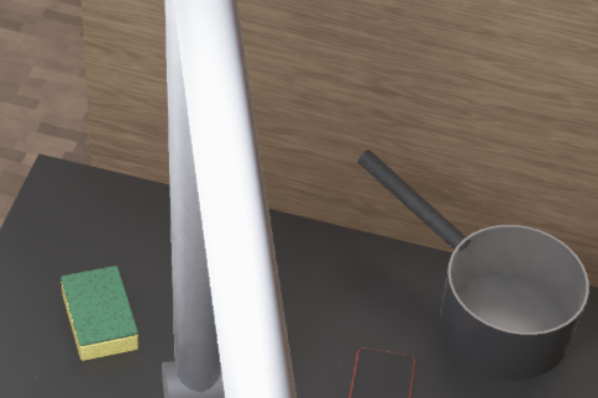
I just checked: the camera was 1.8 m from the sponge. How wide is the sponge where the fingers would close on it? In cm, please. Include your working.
Depth = 180.0 cm (your figure)
Edges: (69, 320), (129, 304)
Size in the image = sqrt((129 - 69)**2 + (320 - 304)**2) = 62 px
Focal length ~ 1510 px
Real size = depth * size in the image / focal length = 180.0 * 62 / 1510 = 7.4 cm
